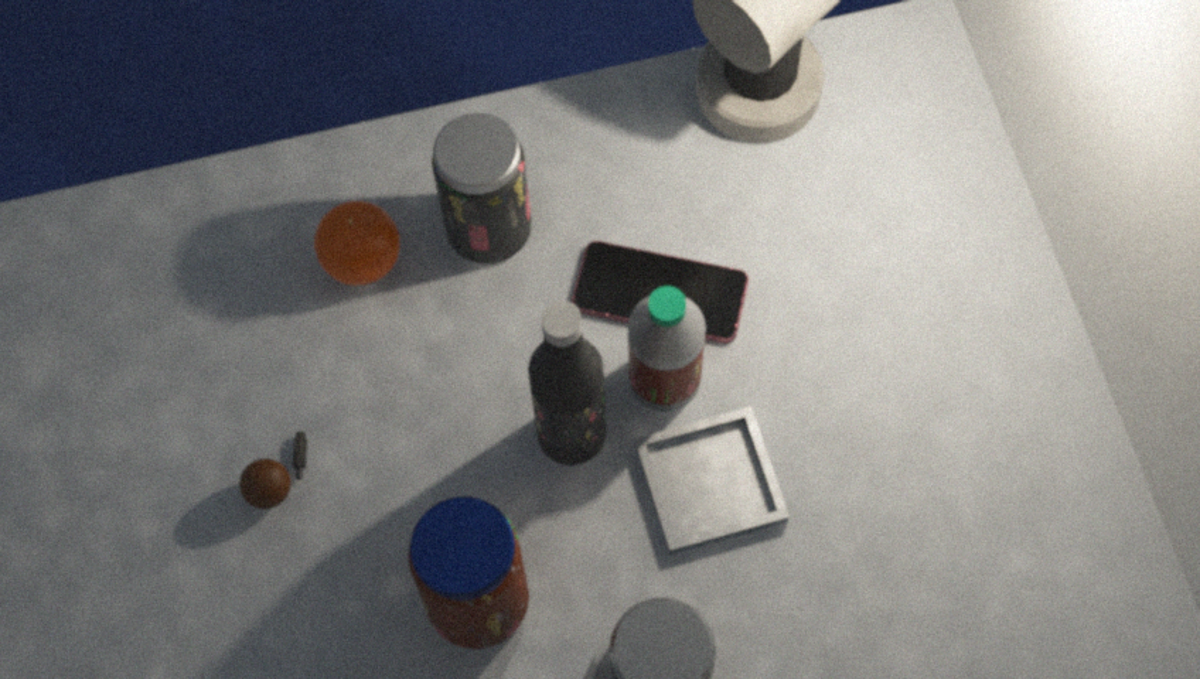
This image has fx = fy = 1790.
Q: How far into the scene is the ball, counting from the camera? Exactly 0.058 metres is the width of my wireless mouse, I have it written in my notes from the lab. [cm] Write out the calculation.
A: Real span ≈ 4.2 cm
Endpoints: (239, 483), (290, 483)
Span in the image = 290 - 239 = 51 px
Depth = focal length × real span / span in the image = 1790 × 4.2 / 51 = 147.4 cm
